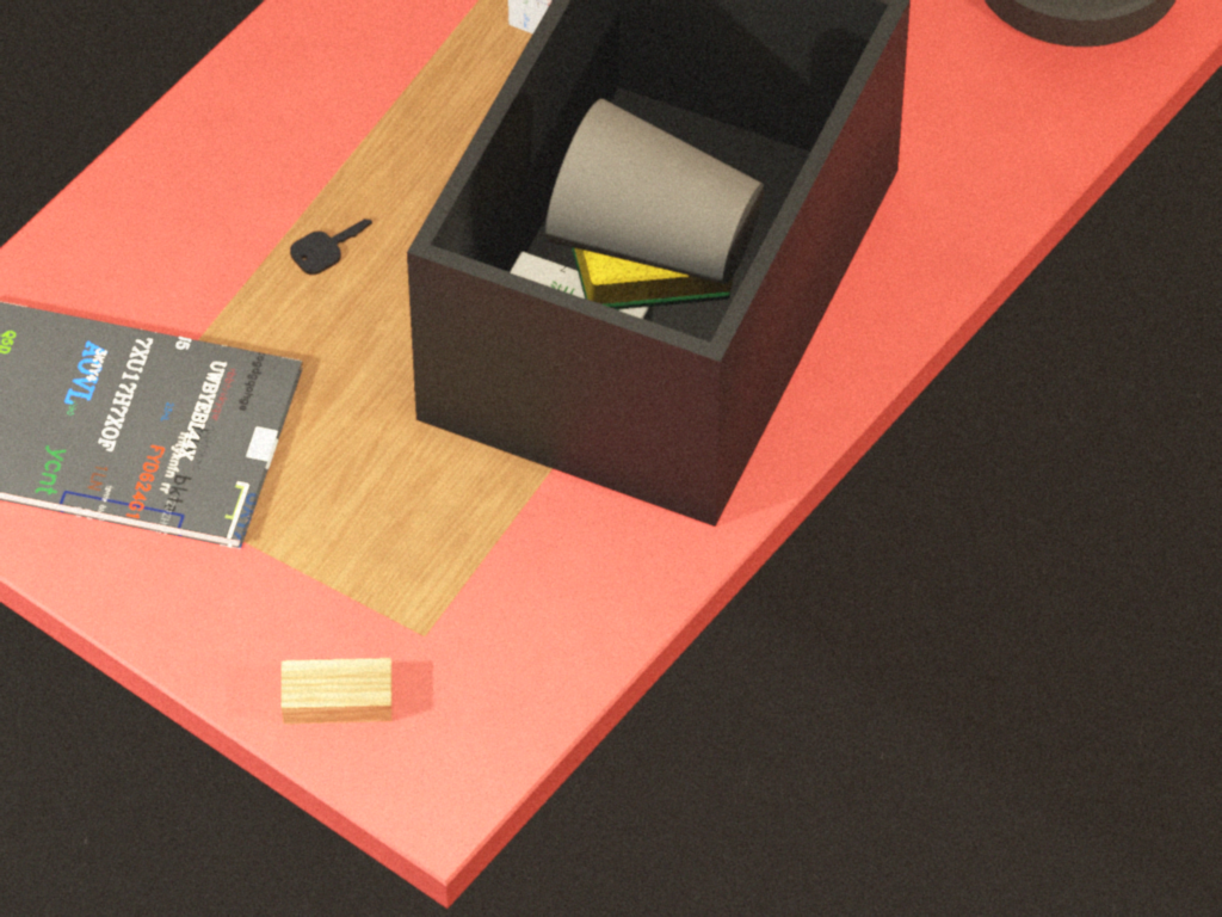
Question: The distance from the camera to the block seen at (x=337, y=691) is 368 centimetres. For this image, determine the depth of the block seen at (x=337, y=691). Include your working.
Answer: Distance = 368.0 cm, as given
So the depth is 368.0 cm.
